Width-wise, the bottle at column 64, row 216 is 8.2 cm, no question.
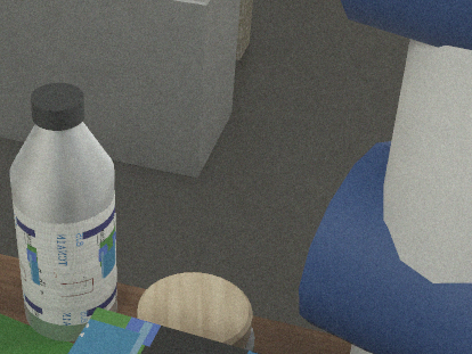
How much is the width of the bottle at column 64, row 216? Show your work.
Actual span = 8.2 cm (given)
So the width is 8.2 cm.
